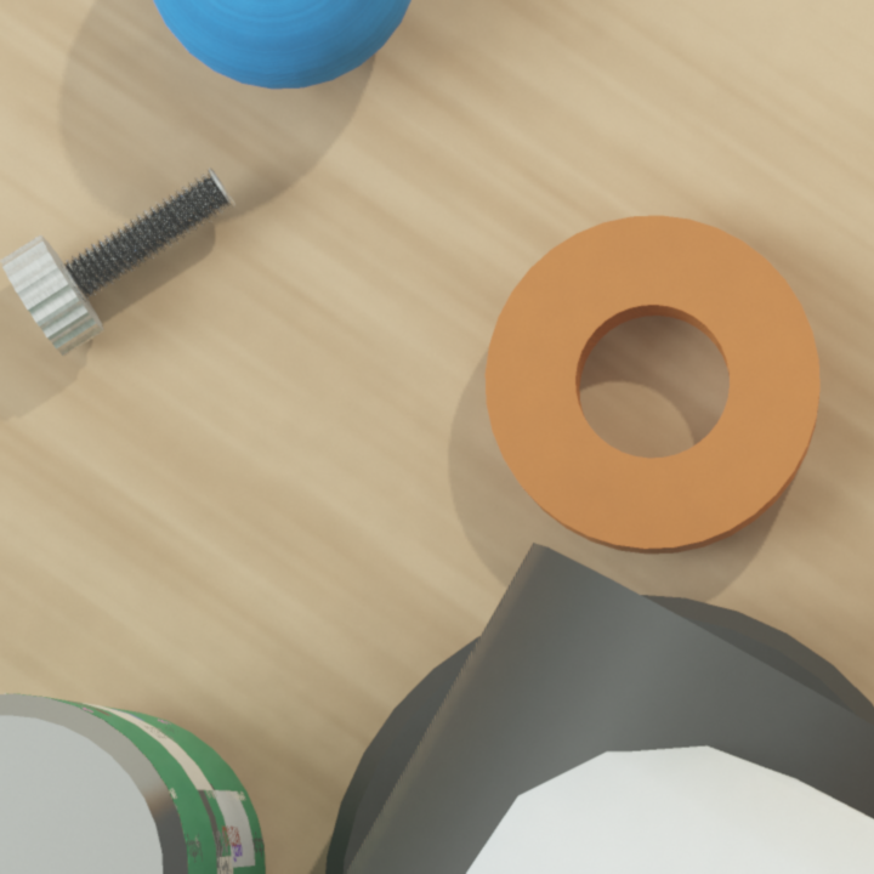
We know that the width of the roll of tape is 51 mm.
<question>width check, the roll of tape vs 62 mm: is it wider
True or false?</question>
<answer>false</answer>
